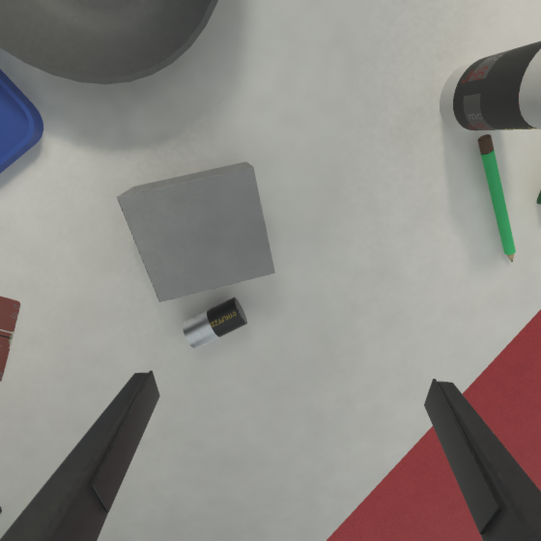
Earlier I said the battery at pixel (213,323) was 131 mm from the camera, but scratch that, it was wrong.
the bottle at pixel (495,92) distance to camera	191 mm
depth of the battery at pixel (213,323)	254 mm
